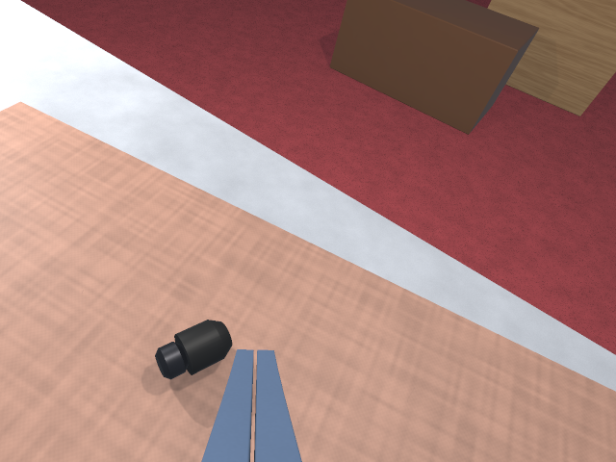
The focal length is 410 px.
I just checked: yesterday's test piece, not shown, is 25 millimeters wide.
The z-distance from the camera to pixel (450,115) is 2054 millimeters.
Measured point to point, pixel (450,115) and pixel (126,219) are 2009 millimeters apart.
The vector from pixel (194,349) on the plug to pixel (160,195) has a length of 149 millimeters.
